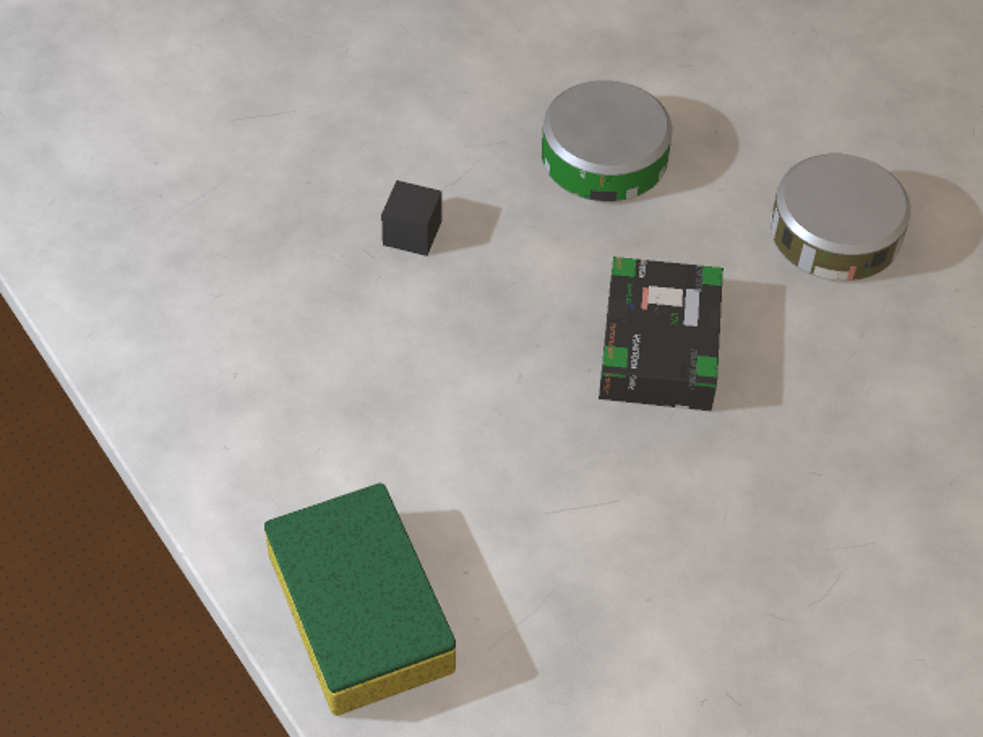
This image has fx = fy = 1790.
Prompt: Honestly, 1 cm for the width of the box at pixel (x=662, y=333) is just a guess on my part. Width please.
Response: ~6.8 cm

